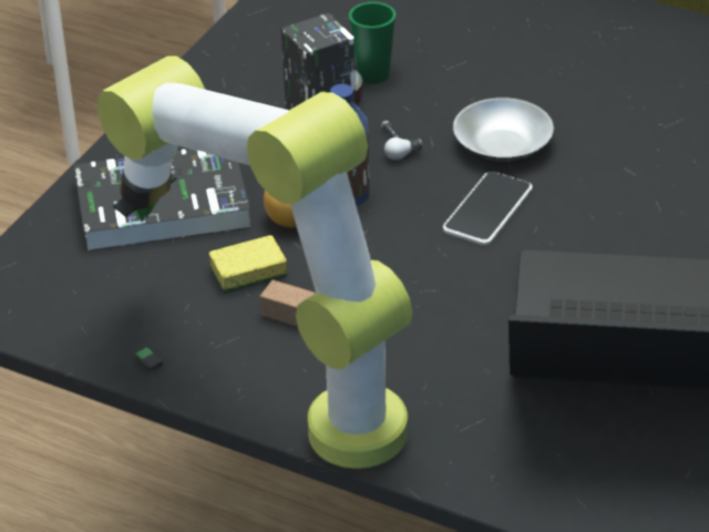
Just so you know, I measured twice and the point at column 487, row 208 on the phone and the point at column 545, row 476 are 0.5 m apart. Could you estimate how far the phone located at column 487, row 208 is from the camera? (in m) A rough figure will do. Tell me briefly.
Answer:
Depth: 2.8 m.
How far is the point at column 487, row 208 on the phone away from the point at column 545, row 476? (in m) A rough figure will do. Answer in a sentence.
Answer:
It comes to 0.5 m.
